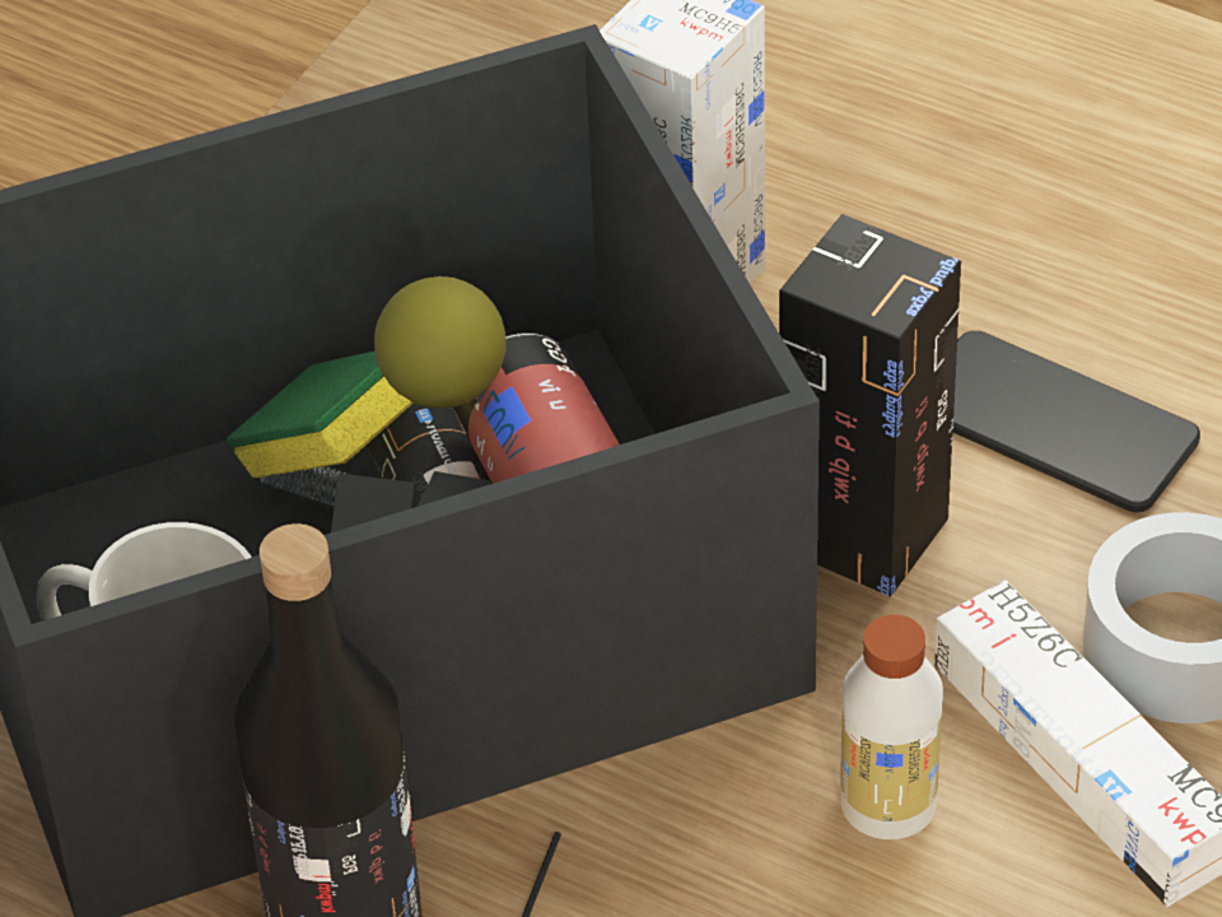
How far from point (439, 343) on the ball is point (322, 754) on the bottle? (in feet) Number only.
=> 0.9
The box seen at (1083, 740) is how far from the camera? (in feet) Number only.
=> 6.3
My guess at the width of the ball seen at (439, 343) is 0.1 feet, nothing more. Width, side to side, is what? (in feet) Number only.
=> 0.2
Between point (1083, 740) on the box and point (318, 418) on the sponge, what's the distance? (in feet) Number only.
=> 1.4
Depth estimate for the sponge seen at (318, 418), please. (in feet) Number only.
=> 6.5
